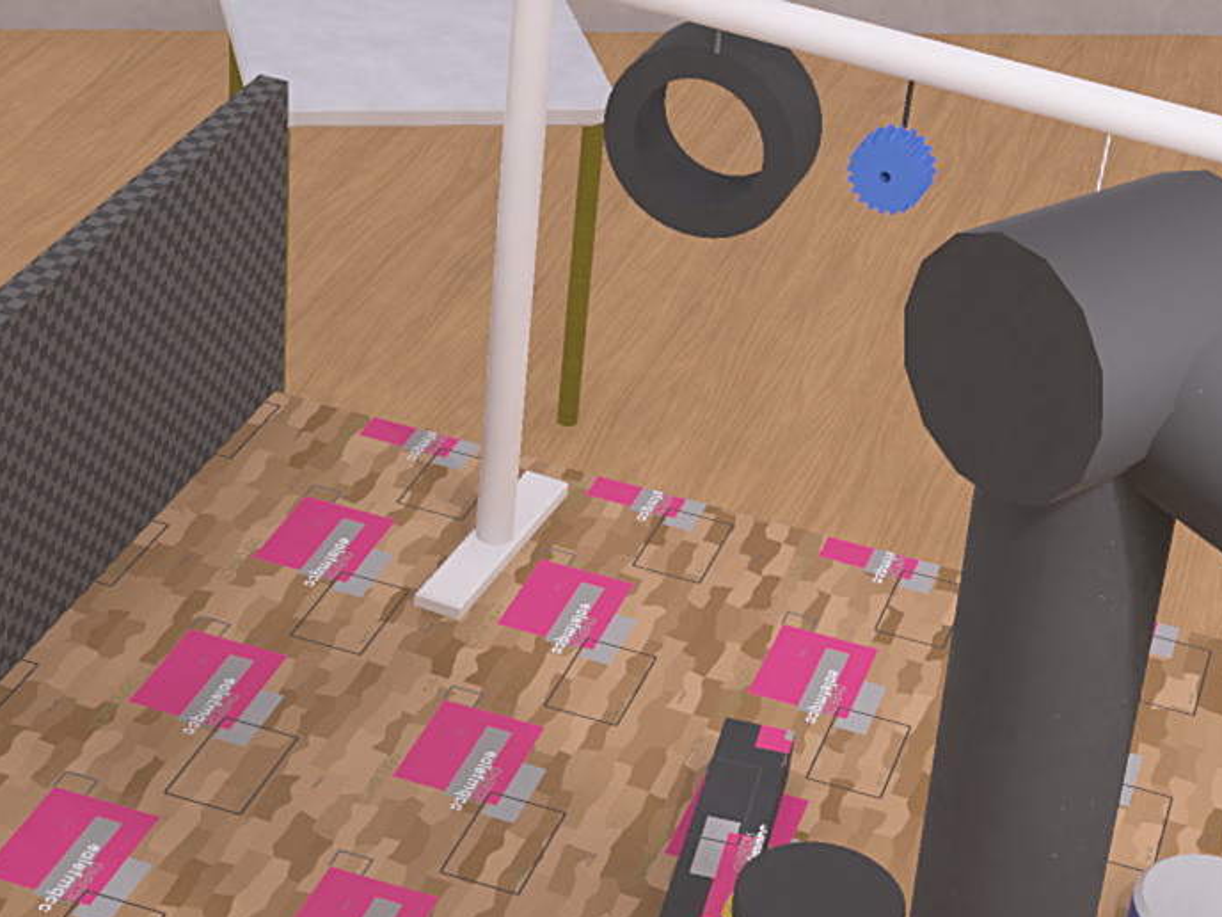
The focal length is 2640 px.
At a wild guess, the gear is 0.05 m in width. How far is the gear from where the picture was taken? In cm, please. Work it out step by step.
Physical size: about 4.2 cm
Edges: (860, 143), (922, 193)
Apparent size = sqrt((922 - 860)^2 + (193 - 143)^2) = 80 px
Distance = focal length * physical size / apparent size = 2640 * 4.2 / 80 = 138.6 cm
